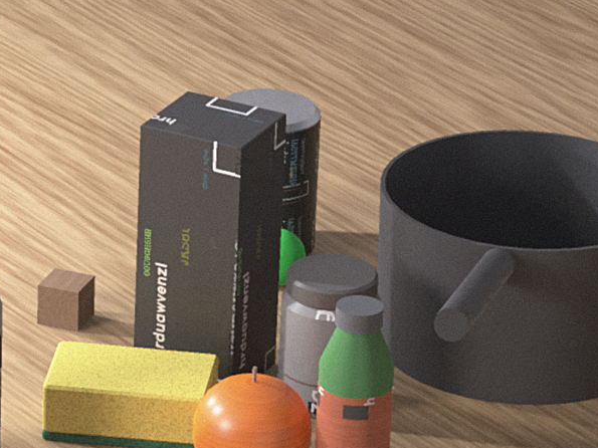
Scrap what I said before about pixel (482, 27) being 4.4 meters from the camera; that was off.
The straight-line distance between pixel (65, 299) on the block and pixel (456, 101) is 0.5 meters.
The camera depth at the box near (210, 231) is 3 meters.
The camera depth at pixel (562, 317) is 3.1 meters.
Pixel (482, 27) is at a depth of 3.7 meters.
